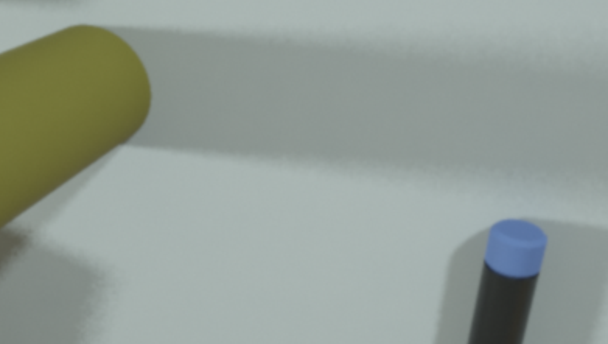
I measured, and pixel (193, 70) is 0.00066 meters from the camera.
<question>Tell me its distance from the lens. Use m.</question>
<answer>About 0.176 meters, going by the photo. Is 0.00066 meters a typo?</answer>
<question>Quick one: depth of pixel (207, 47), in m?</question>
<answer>0.173 meters</answer>
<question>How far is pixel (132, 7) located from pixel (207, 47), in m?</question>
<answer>0.018 meters</answer>
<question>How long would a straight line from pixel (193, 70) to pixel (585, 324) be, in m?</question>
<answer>0.101 meters</answer>
